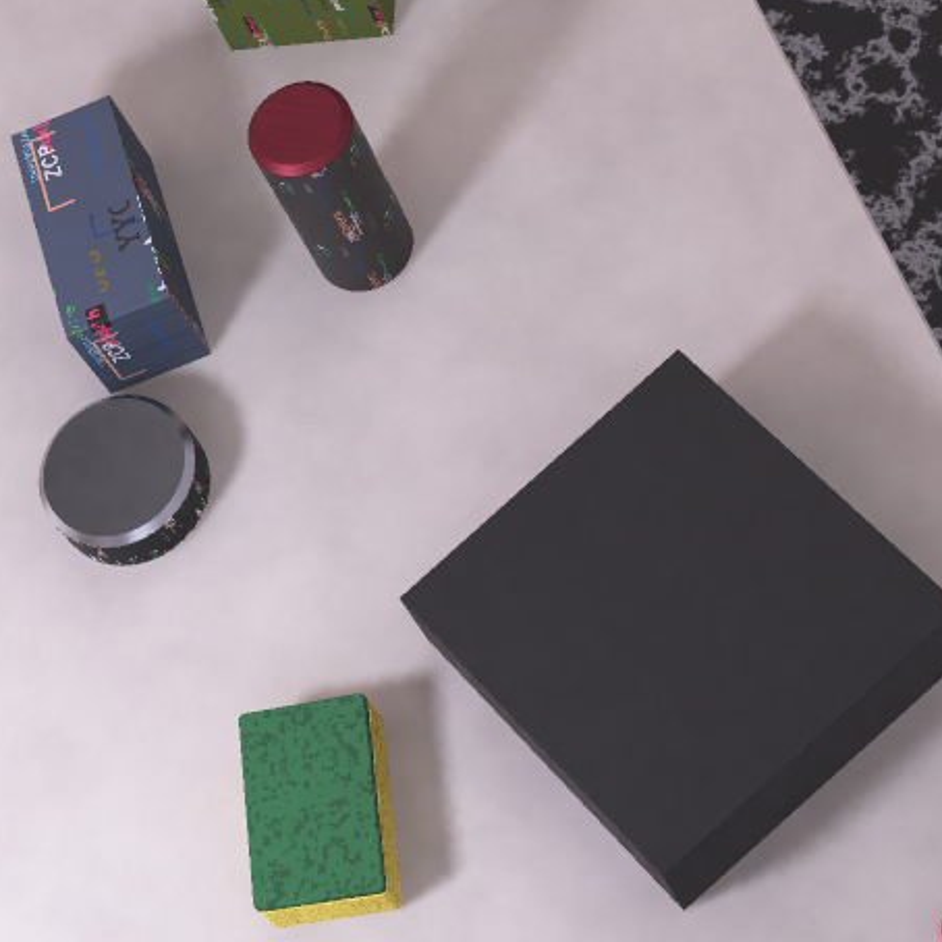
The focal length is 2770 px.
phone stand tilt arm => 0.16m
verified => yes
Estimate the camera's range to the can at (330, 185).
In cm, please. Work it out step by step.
Physical span ~ 5.1 cm
Edge pixels: (285, 210), (377, 162)
Apparent span = sqrt((377 - 285)**2 + (210 - 162)**2) = 104 px
Depth = focal length * physical span / apparent span = 2770 * 5.1 / 104 = 135.8 cm
